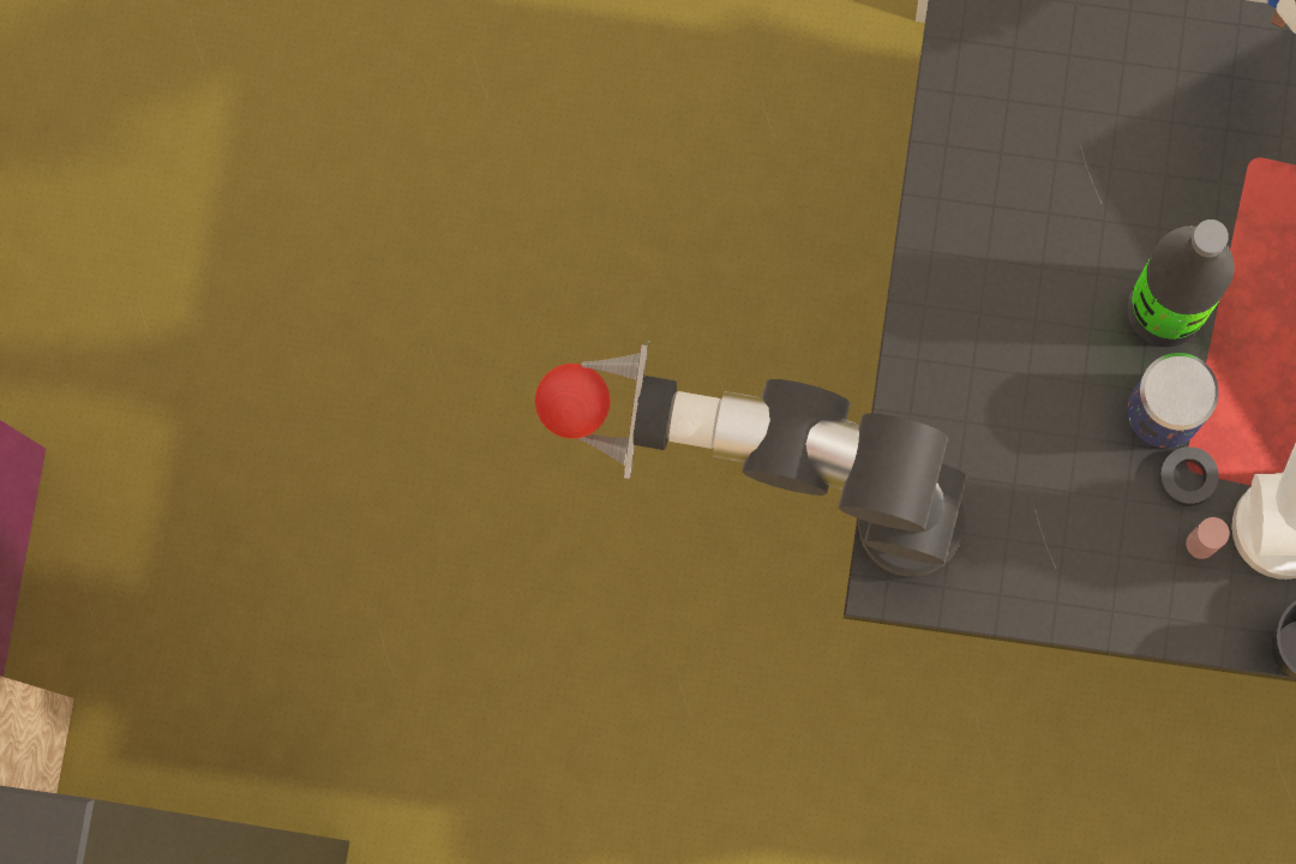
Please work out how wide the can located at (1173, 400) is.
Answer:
about 0.07m
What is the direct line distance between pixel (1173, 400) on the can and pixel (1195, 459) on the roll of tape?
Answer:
about 0.11m
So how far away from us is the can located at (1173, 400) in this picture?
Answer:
about 2.62m
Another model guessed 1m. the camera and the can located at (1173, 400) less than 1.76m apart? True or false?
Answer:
false
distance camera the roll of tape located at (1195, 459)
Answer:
about 2.7m
